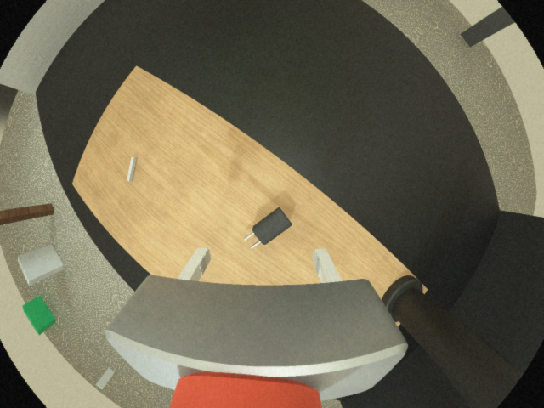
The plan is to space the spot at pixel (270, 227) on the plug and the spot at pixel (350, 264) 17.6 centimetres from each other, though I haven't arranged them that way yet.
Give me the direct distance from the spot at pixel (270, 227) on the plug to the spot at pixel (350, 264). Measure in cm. Around 13.3 centimetres
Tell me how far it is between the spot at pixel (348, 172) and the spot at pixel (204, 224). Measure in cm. Around 19.7 centimetres
